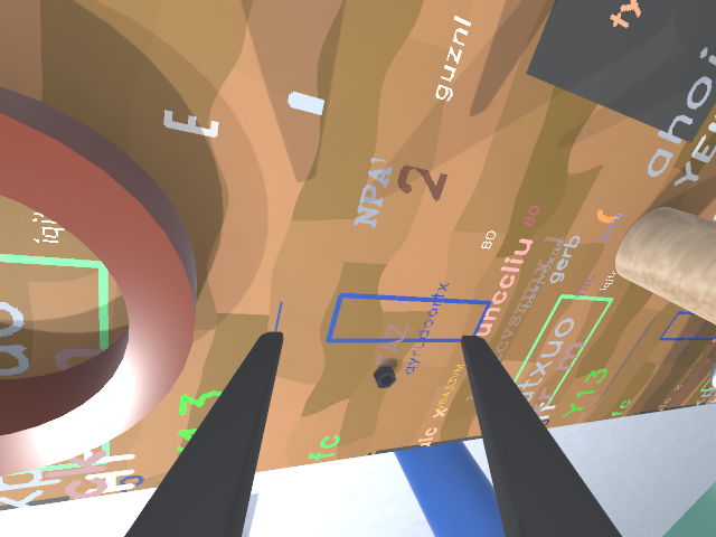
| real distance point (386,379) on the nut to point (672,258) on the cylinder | 0.15 meters |
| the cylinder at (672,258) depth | 0.18 meters |
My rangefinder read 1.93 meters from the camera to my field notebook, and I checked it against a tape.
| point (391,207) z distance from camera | 0.14 meters |
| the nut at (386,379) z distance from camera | 0.18 meters |
